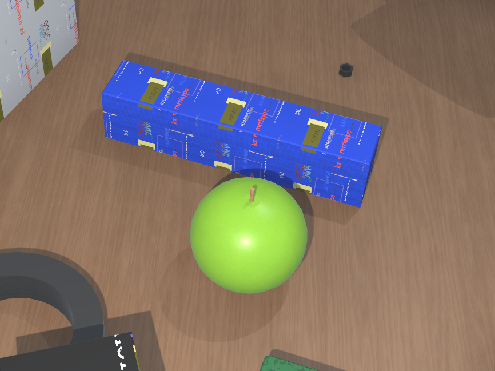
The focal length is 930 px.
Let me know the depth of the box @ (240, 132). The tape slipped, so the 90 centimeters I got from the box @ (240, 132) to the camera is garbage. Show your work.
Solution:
Actual size ≈ 5.6 cm
Edges: (226, 170), (247, 91)
Size in pixels = sqrt((247 - 226)^2 + (170 - 91)^2) = 82 px
Depth = focal length * actual size / size in pixels = 930 * 5.6 / 82 = 63.5 cm
